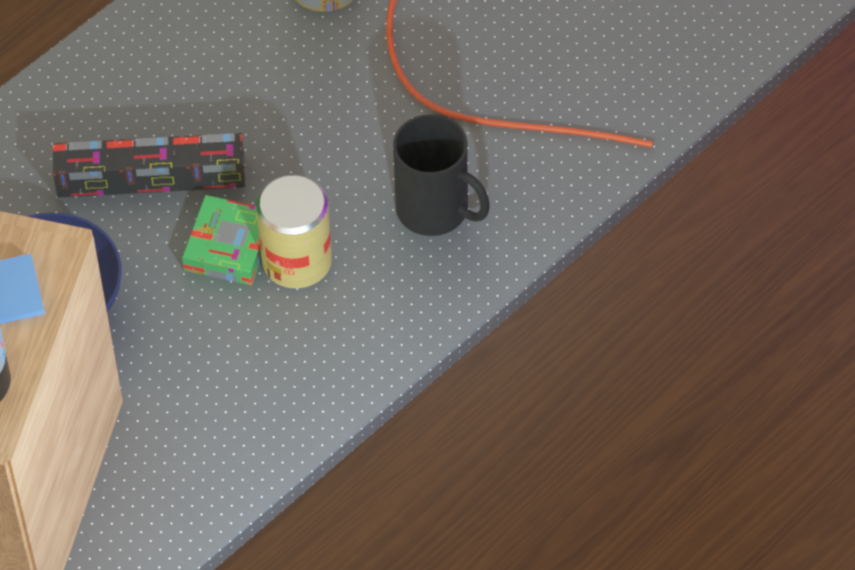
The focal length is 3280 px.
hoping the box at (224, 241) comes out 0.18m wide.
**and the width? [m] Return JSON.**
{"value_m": 0.07}

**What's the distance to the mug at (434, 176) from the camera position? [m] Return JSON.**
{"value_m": 3.39}

